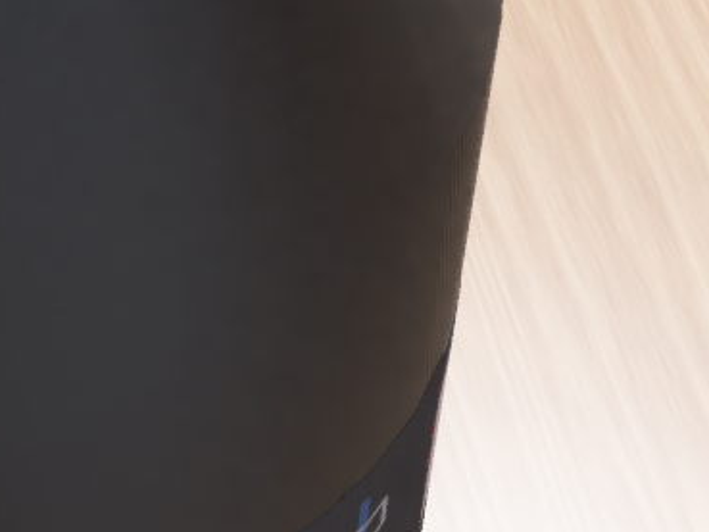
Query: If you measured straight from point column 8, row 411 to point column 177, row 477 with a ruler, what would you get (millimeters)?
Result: Close to 18 millimetres.
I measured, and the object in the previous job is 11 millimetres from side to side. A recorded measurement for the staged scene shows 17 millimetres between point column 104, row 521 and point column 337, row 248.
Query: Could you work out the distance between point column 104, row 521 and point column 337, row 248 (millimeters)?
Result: Using the given value, 17 millimetres.
